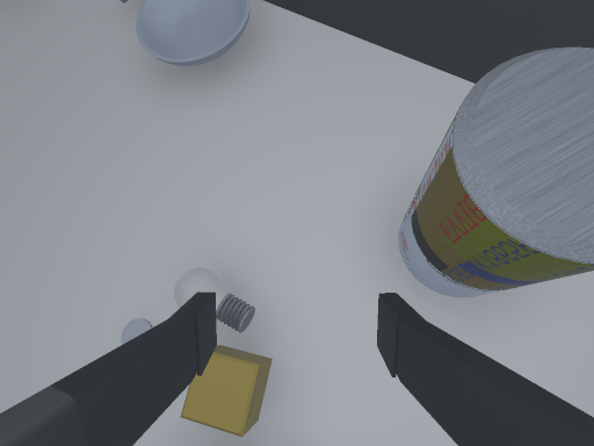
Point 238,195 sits 24 cm from the camera.
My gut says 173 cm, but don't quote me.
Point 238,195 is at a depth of 24 cm.
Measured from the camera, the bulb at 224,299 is 19 cm away.
